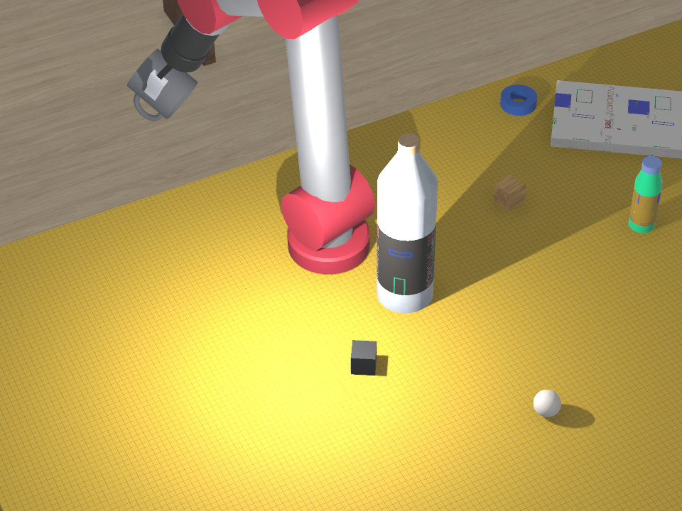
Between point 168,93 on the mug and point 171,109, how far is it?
0.1 ft
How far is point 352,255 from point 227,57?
5.7 ft
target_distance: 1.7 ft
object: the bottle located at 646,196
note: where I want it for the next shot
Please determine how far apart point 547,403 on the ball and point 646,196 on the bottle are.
1.4 ft
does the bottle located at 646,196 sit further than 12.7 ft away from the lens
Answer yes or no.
no
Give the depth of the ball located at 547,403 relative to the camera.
7.3 ft
